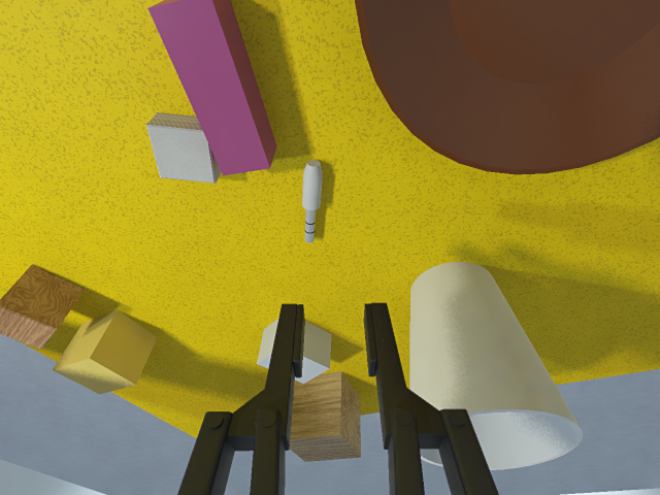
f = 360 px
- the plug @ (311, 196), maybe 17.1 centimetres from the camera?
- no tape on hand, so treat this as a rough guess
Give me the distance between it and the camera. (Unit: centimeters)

21.6 centimetres

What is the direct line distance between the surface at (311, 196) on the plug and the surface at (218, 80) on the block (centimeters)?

8 centimetres

